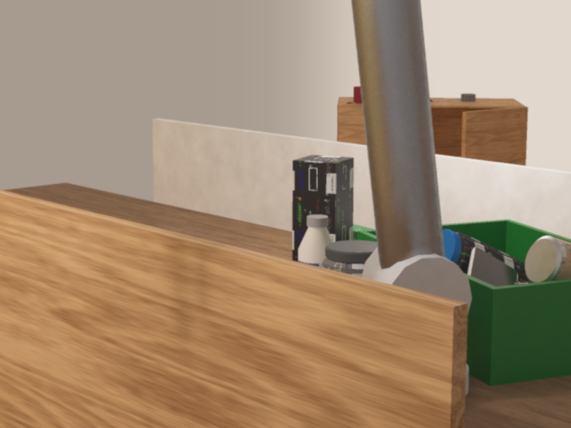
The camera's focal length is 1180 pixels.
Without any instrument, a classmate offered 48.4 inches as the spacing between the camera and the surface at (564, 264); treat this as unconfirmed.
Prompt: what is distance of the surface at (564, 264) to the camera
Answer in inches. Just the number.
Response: 58.1

